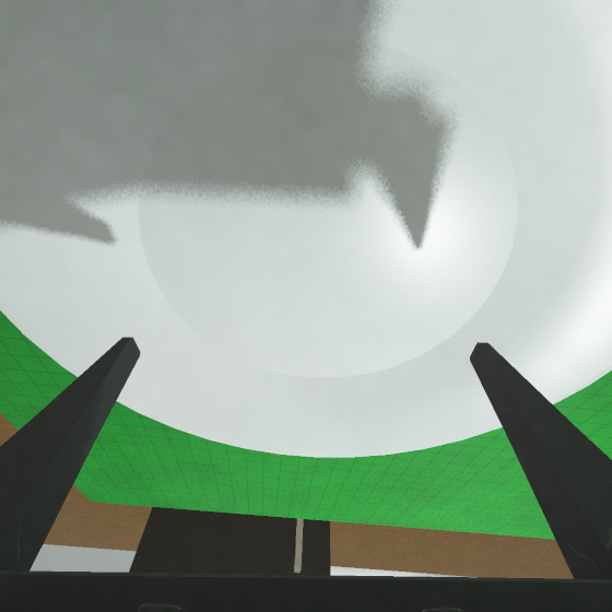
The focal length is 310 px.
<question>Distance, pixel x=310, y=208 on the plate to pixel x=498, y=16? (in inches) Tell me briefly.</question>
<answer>Straight-line distance, pixel x=310, y=208 on the plate to pixel x=498, y=16: 2.4 inches.</answer>
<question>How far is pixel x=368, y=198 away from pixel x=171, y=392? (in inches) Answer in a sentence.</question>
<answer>As the crow flies, pixel x=368, y=198 to pixel x=171, y=392 is 5 inches.</answer>
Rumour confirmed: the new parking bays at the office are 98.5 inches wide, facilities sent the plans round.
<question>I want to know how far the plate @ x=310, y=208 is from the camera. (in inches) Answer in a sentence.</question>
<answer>The camera sees the plate @ x=310, y=208 at a depth of 4 inches.</answer>
